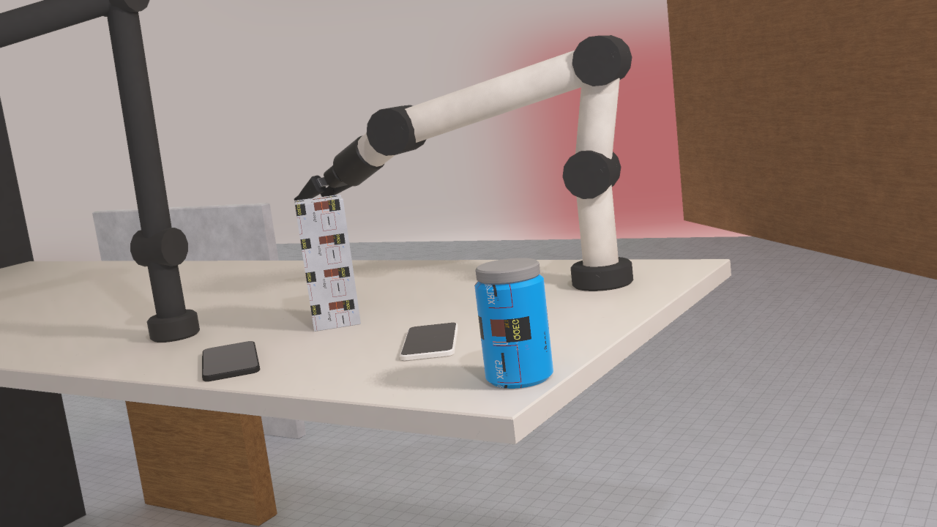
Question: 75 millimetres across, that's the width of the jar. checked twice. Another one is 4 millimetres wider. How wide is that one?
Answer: 79 millimetres

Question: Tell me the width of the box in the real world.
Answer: 69 millimetres

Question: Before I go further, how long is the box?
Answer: 195 millimetres

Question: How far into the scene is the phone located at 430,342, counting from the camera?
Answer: 1279 millimetres

